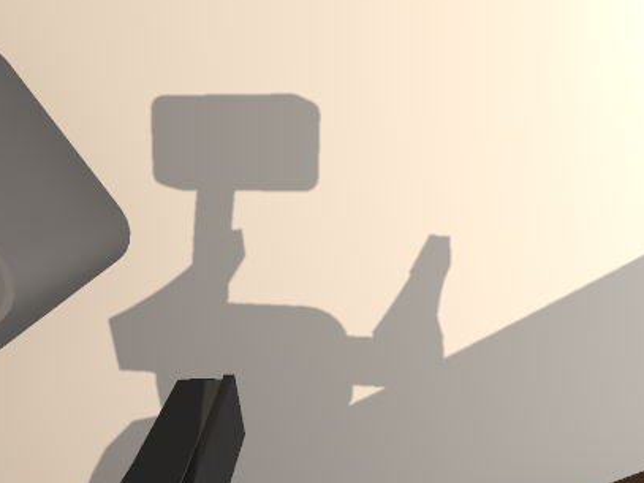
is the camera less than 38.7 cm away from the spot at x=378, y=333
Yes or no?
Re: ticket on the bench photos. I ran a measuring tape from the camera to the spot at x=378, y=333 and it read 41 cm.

No.

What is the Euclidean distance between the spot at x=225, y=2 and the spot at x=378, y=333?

I get 21.6 cm.

